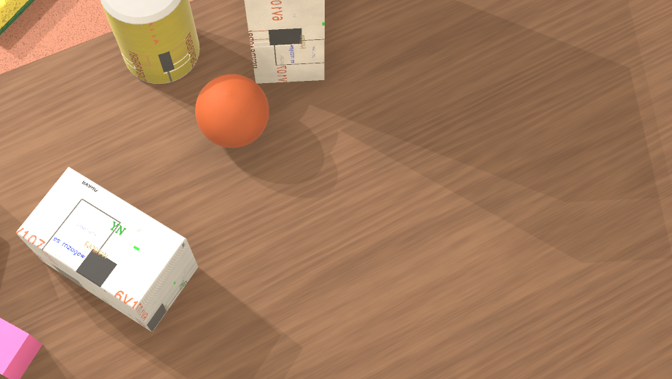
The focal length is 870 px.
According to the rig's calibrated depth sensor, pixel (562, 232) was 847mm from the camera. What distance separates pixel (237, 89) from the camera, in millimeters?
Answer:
822mm.
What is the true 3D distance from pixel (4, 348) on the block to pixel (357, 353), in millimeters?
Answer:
It comes to 313mm.
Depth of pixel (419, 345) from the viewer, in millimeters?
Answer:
The camera is 802mm from pixel (419, 345).
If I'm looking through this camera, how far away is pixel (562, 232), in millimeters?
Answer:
The depth is 847mm.
